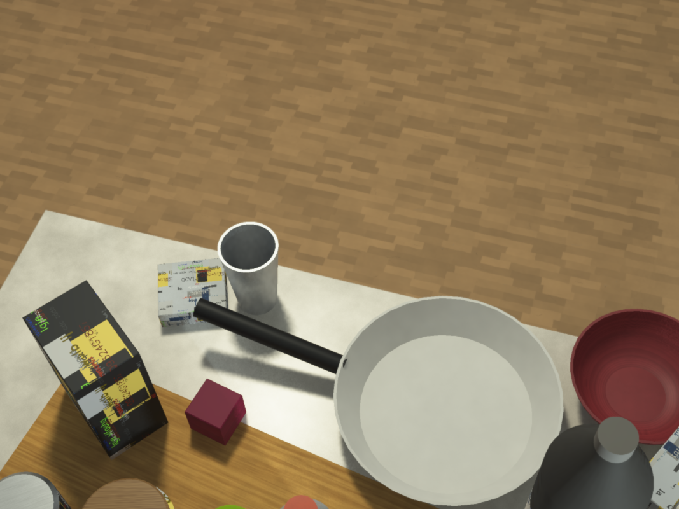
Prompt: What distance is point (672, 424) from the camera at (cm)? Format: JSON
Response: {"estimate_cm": 104.5}

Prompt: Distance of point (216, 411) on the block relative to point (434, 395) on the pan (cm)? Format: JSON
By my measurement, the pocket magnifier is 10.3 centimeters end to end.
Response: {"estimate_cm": 23.6}

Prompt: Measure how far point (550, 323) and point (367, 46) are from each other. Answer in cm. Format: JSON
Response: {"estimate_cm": 91.8}

